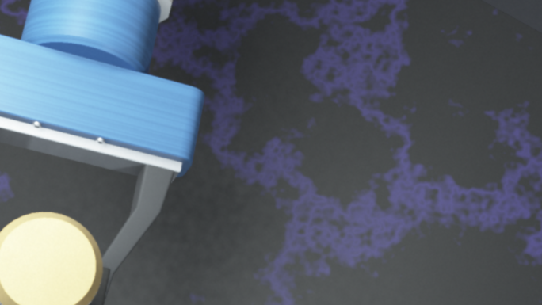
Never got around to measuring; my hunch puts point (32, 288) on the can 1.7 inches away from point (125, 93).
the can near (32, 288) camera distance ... 23 inches.
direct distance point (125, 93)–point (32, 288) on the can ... 5.5 inches.
